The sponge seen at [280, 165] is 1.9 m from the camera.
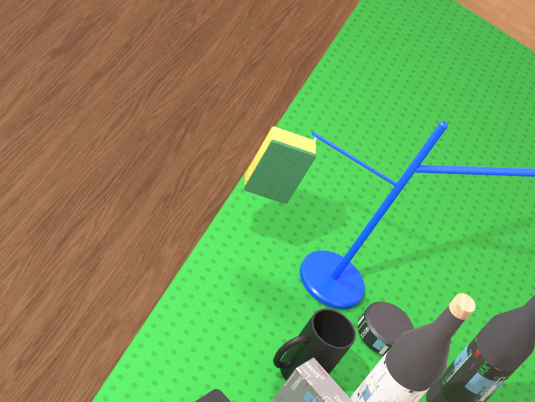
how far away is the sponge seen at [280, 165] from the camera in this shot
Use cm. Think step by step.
Distance = 190.0 cm, as given
No estimate is needed, so the answer is 190.0 cm.
